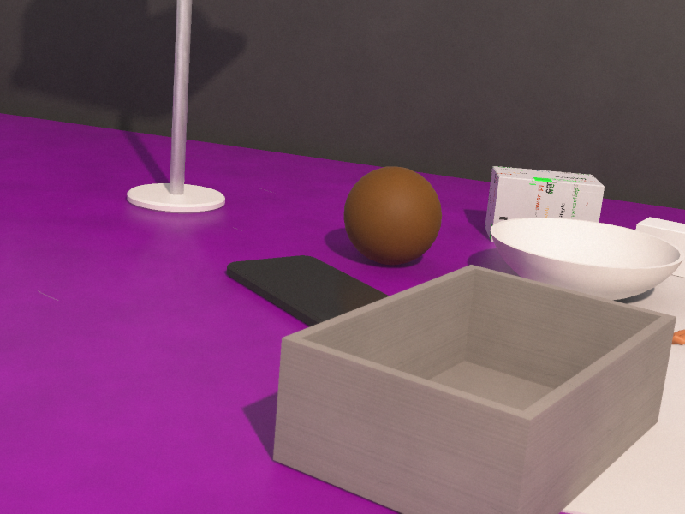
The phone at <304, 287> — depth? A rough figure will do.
68 cm
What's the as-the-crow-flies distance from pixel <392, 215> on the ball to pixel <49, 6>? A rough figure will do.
71 cm
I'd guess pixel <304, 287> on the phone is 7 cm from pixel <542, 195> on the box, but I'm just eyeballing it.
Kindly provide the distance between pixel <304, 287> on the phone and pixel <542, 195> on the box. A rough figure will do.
27 cm
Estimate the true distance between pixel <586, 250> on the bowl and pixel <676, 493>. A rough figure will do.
36 cm
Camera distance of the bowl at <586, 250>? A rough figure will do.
80 cm
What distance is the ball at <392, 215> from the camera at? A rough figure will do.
74 cm
